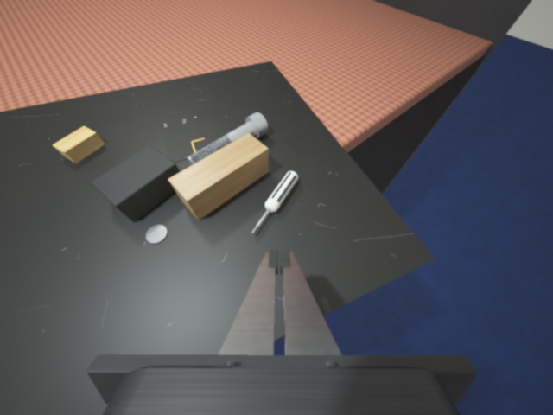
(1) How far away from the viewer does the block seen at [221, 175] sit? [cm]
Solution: 22.9 centimetres.
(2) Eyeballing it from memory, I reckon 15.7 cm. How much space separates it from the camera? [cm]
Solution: 22.9 centimetres.
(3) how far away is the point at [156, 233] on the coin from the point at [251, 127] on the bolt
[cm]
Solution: 18 centimetres.
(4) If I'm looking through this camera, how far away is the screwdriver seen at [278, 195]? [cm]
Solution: 24.7 centimetres.
